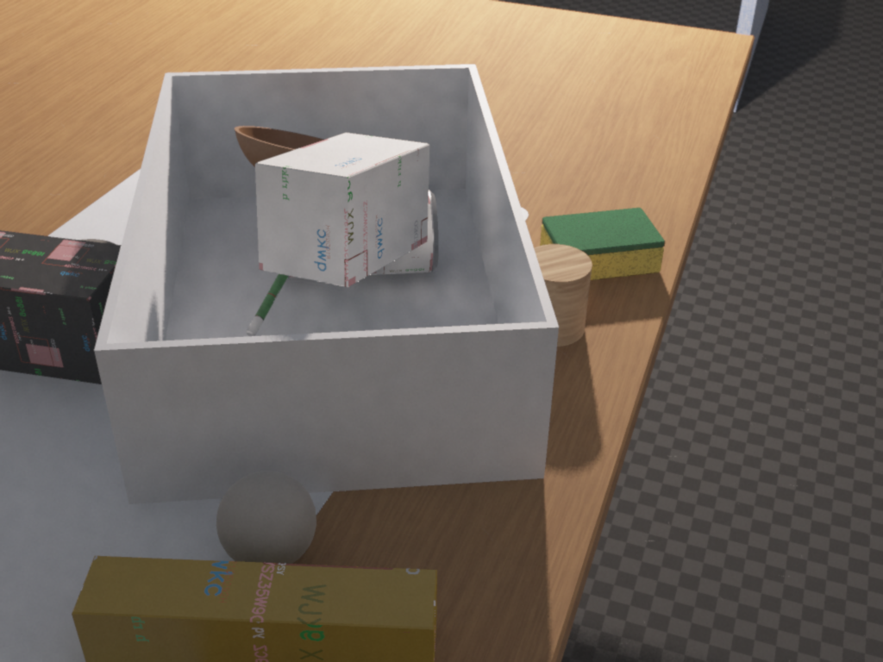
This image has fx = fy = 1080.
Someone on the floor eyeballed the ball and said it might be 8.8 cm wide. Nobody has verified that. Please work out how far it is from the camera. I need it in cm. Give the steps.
True size ≈ 5.5 cm
Edge pixels: (216, 514), (315, 518)
Size in the image = √((315 - 216)² + (518 - 514)²) = 99 px
Distance from the camera = focal length × true size / size in the image = 1080 × 5.5 / 99 = 60.0 cm
